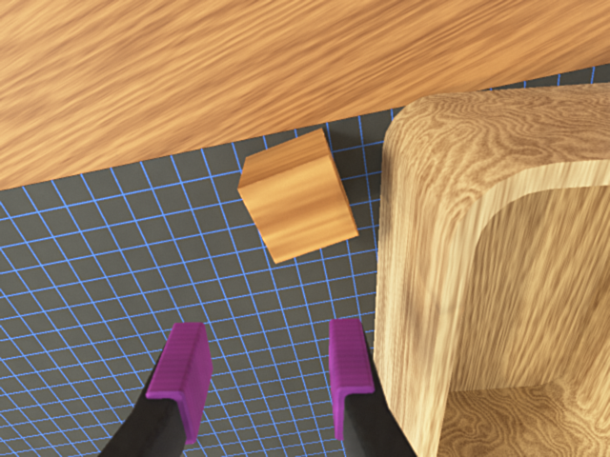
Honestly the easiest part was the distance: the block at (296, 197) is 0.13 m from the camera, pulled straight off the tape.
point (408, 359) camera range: 0.14 m.
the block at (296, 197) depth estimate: 0.13 m.
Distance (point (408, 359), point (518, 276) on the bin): 0.09 m.
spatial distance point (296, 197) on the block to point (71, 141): 0.09 m.
